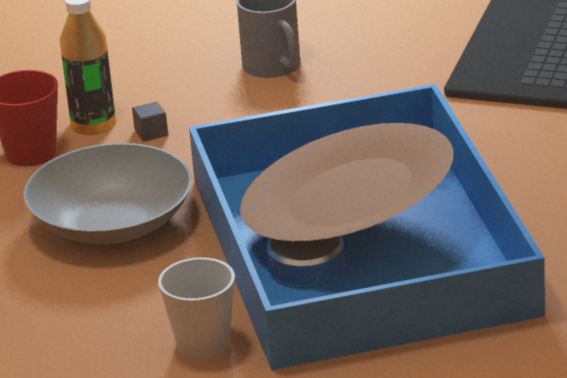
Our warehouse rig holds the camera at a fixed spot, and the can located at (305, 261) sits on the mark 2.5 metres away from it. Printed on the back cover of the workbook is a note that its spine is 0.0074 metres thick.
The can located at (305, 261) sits 2.5 metres from the camera.
